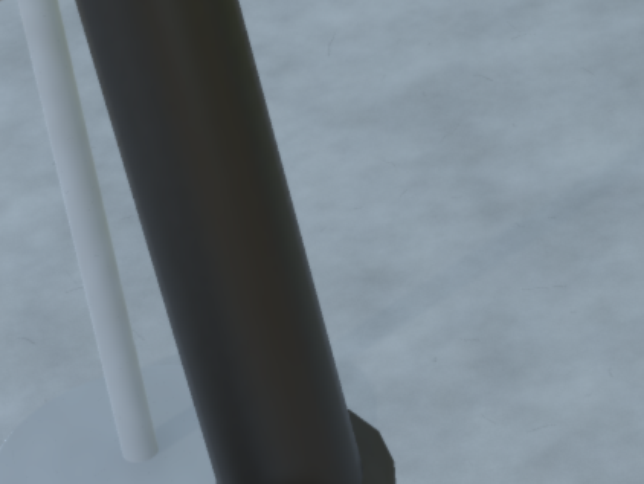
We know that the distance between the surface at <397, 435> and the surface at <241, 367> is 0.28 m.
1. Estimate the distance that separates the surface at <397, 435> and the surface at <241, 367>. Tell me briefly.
Straight line: 0.28 m.
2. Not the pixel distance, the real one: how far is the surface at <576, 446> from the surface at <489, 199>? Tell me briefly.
Straight line: 0.179 m.
